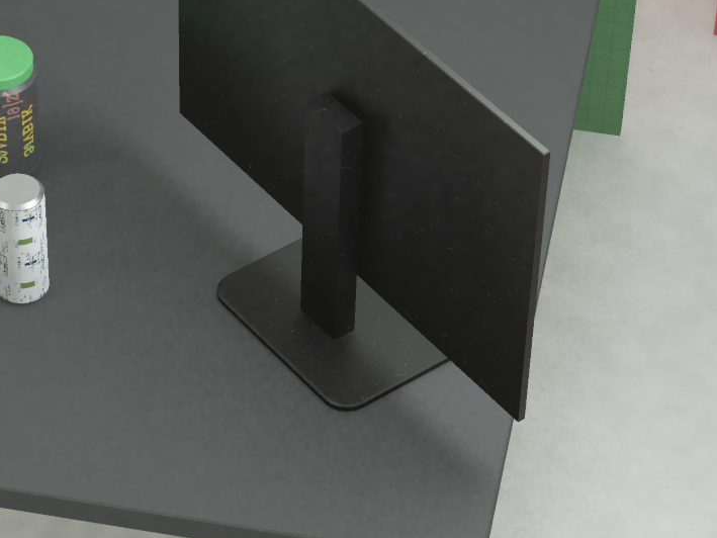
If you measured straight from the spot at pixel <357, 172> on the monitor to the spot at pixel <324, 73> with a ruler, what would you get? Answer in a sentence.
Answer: I get 0.3 ft.
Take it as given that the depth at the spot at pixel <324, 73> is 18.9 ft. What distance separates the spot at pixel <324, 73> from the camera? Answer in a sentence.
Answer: The stated value is 18.9 ft.
